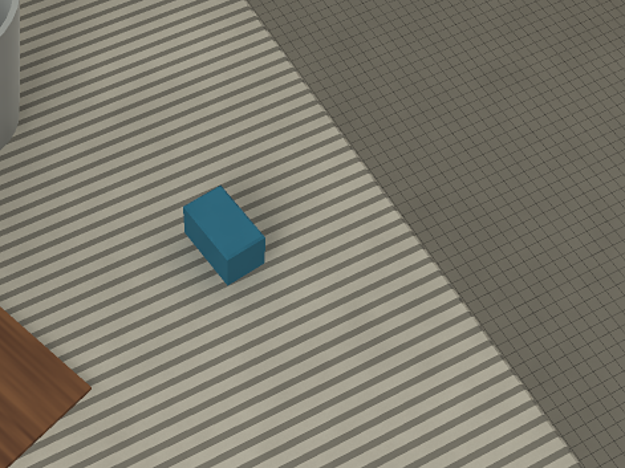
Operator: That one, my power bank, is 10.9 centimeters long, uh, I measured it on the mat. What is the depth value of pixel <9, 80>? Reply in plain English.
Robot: The camera sees pixel <9, 80> at a depth of 54.5 centimeters.
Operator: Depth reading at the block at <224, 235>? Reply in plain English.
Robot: In camera coordinates, the block at <224, 235> has a depth of 53.2 centimeters.
